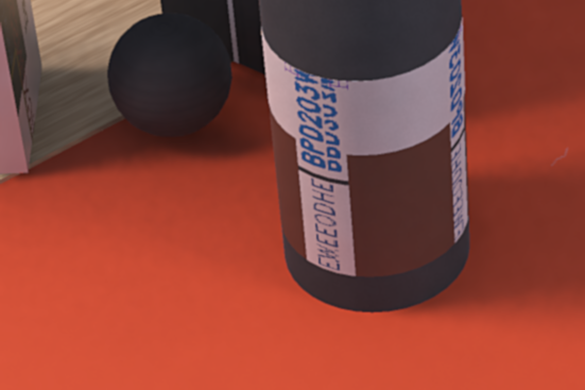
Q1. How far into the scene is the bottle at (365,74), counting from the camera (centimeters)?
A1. 68.6

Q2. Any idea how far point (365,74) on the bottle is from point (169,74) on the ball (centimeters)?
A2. 11.4

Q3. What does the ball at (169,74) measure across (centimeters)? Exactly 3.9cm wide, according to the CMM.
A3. 3.9

